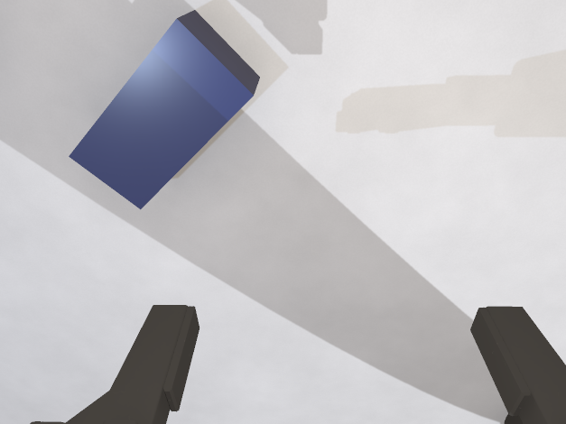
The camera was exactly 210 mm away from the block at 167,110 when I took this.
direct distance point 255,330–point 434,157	221 mm
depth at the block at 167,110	210 mm
